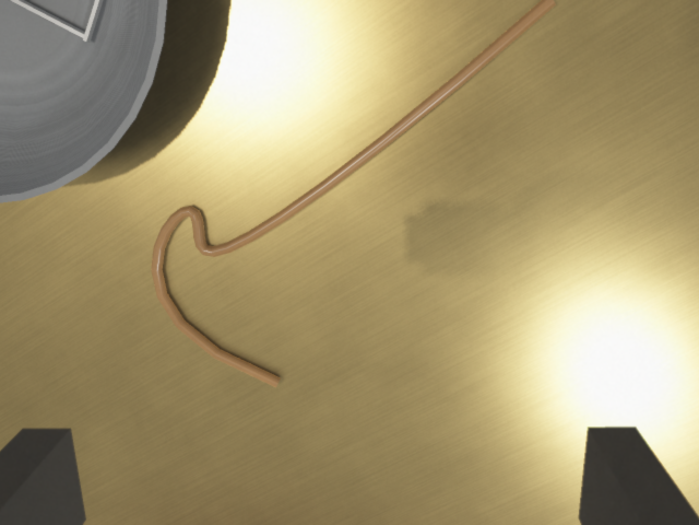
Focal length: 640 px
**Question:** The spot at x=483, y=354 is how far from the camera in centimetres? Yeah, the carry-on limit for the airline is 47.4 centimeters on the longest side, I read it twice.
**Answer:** 31.1 cm

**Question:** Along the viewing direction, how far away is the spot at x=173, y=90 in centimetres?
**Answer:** 29.1 cm

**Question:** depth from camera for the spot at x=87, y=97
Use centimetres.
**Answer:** 28.6 cm

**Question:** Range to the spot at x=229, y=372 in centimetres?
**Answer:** 33.4 cm

